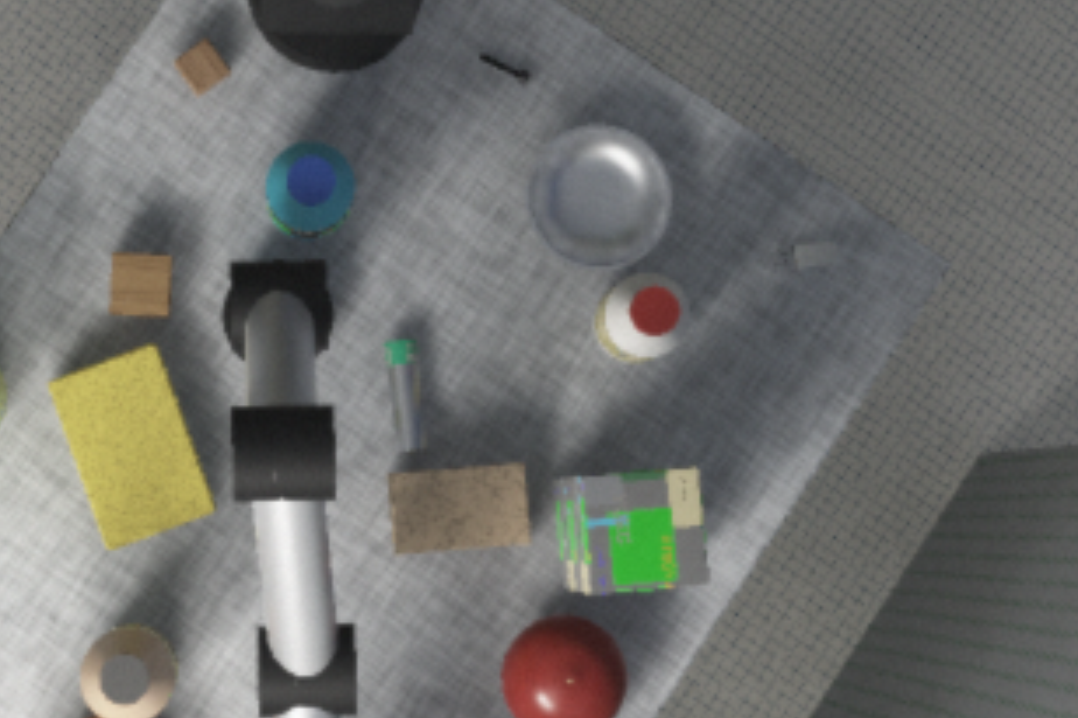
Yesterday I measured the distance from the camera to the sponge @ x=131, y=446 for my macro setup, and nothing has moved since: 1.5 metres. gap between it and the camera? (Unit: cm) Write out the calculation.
Depth = 150.0 cm, as given
There's nothing to calculate: the depth is 150.0 cm.
